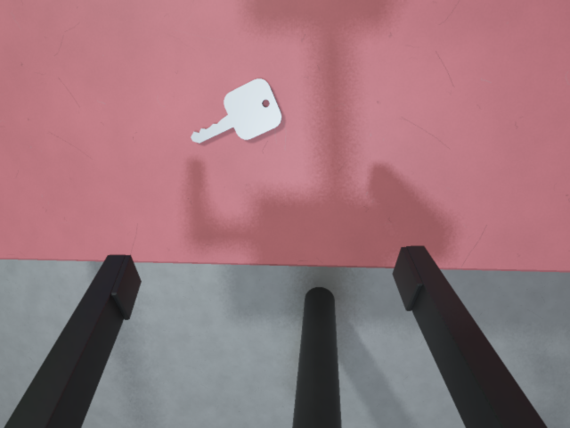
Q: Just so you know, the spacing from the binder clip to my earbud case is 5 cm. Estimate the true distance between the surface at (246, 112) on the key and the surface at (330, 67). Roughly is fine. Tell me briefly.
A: 5 cm
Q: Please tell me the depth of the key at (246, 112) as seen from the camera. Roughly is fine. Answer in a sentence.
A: It's 18 cm away.
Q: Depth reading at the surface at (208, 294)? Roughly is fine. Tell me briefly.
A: Roughly 110 cm from the viewpoint.
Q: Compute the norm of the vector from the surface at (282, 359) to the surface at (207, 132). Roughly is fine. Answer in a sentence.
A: They're about 109 cm apart.
